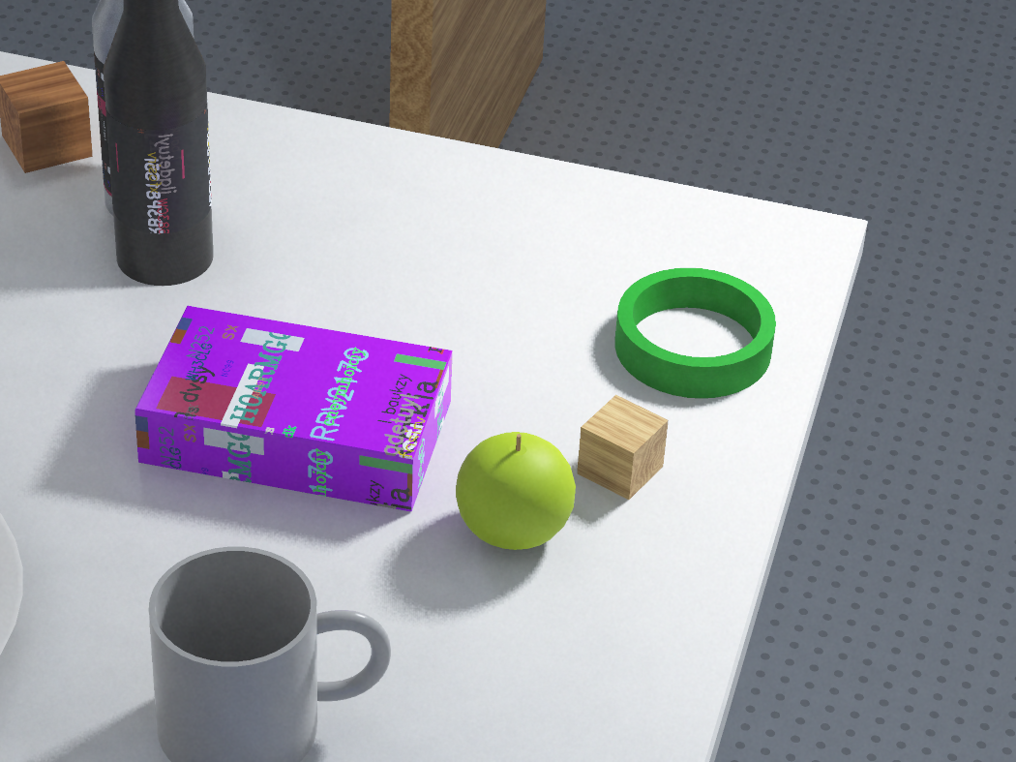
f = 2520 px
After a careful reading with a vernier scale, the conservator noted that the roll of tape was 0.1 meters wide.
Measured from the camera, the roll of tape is 1.6 meters away.
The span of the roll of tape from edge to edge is 0.1 meters.
